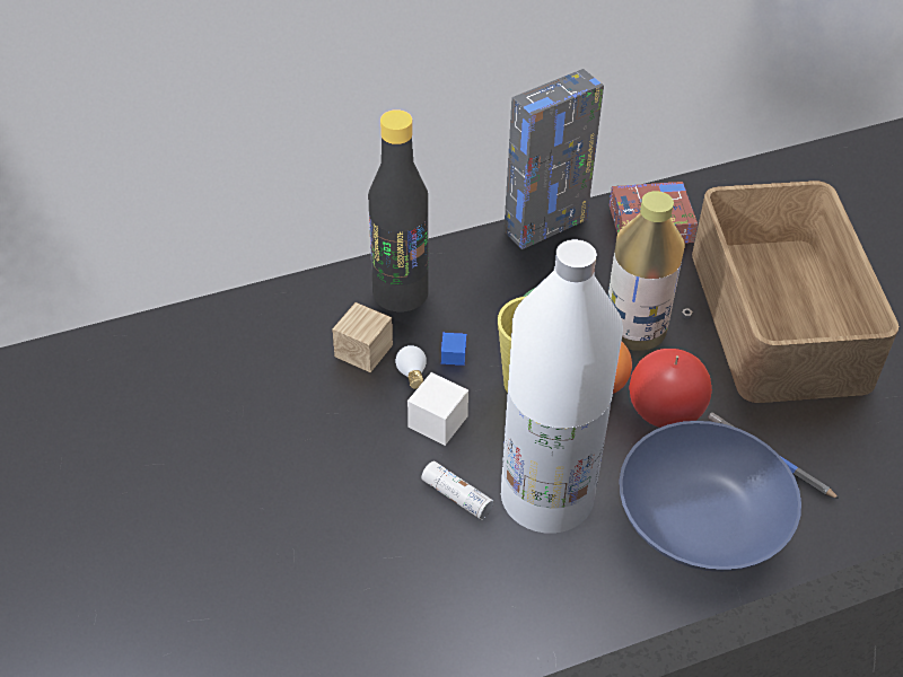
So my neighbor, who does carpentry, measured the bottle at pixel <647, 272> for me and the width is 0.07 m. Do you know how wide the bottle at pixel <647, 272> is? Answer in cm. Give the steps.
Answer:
Actual size ≈ 7.0 cm (from the question)
Answer: 7.0 cm
